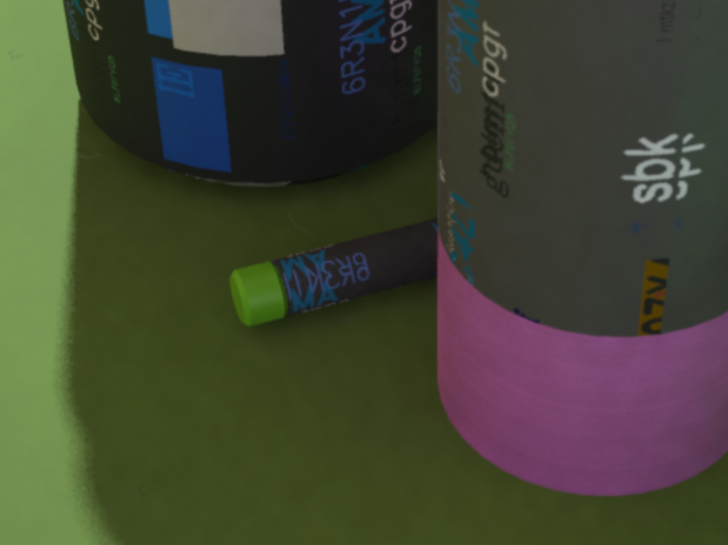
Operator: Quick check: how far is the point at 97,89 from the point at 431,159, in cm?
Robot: 7.3
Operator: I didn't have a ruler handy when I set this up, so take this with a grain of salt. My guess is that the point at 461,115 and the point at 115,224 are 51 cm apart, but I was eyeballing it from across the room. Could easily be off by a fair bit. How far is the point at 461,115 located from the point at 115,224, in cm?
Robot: 11.8
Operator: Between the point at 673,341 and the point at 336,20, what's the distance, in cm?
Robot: 10.1
